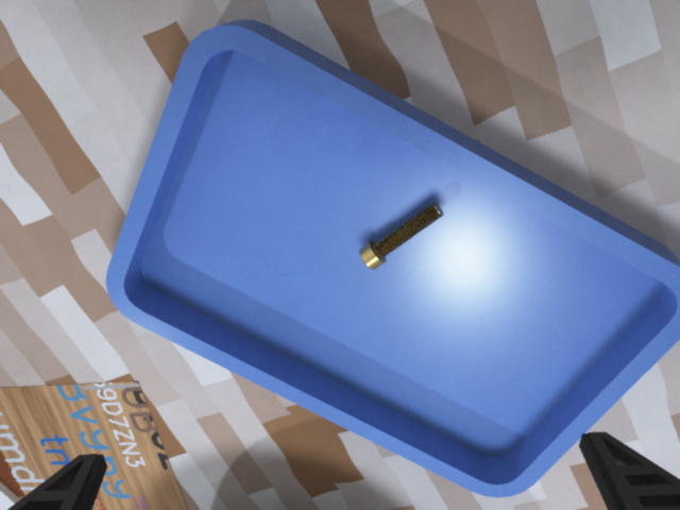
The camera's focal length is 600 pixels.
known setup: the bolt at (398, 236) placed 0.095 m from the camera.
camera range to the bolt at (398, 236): 0.095 m
